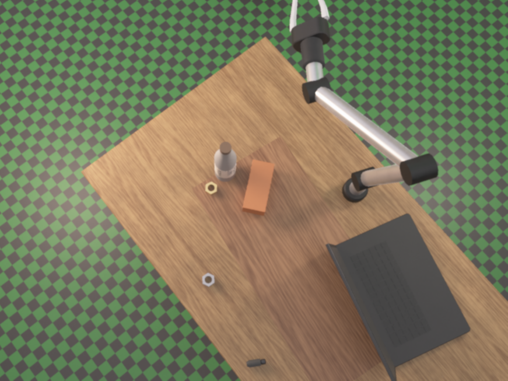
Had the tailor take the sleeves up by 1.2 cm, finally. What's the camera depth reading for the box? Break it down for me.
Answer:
Real span ~ 6.2 cm
Endpoints: (247, 185), (269, 189)
Span in the image = sqrt((269 - 247)**2 + (189 - 185)**2) = 22 px
Focal length ~ 570 px
Distance from the camera = focal length * real span / span in the image = 570 * 6.2 / 22 = 160.6 cm
